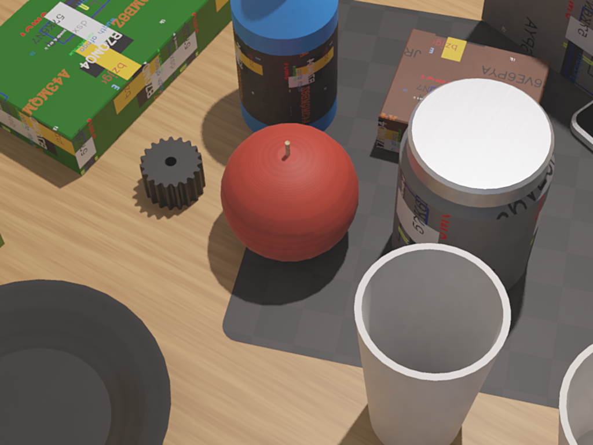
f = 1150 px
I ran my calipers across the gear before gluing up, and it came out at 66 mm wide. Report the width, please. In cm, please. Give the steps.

True size ≈ 6.6 cm (as stated)
Answer: 6.6 cm
